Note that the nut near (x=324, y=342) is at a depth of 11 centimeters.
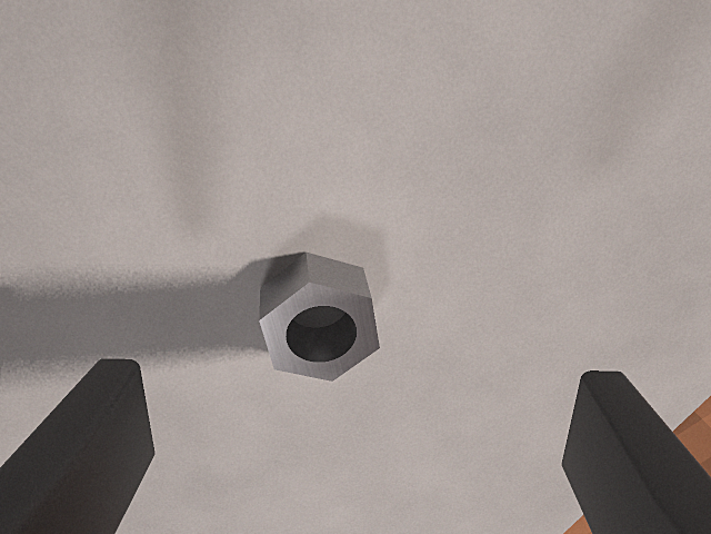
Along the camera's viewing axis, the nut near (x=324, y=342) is 11 centimeters out.
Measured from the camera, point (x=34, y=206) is 9 centimeters away.
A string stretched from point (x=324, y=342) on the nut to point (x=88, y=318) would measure 5 centimeters.
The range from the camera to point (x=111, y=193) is 9 centimeters.
